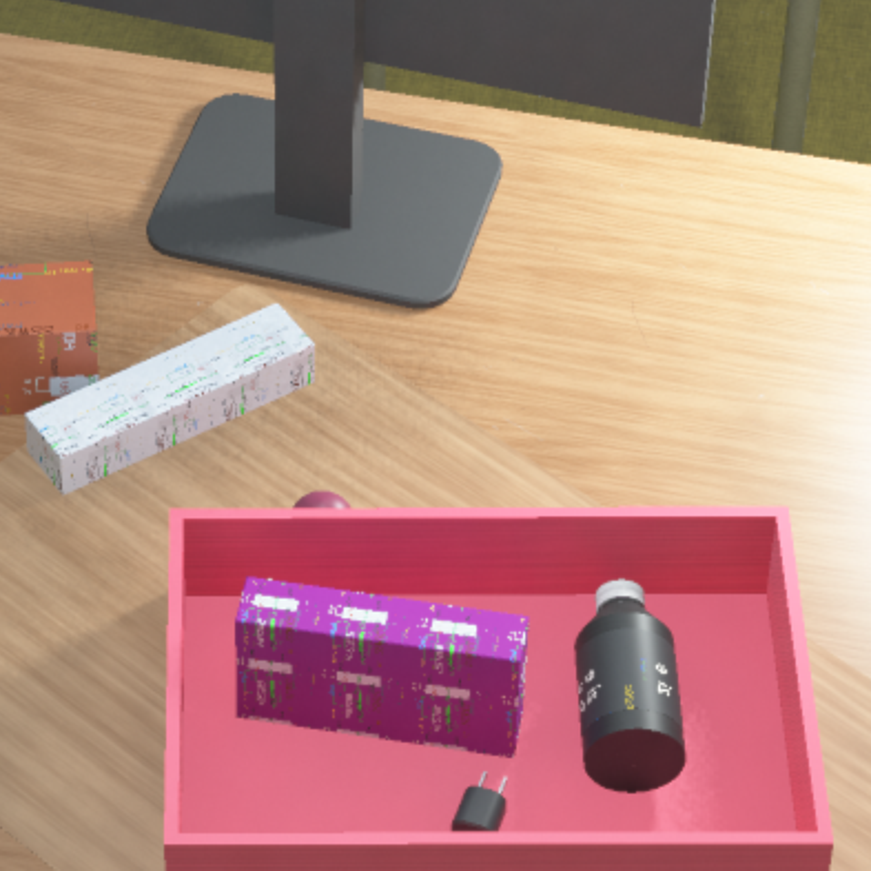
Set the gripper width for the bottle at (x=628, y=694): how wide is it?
My estimate is 0.06m.
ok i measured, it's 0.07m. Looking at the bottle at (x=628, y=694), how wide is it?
It's 0.07m.
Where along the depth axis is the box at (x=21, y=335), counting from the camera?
The depth is 3.07m.
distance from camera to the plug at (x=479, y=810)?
Depth: 2.79m.
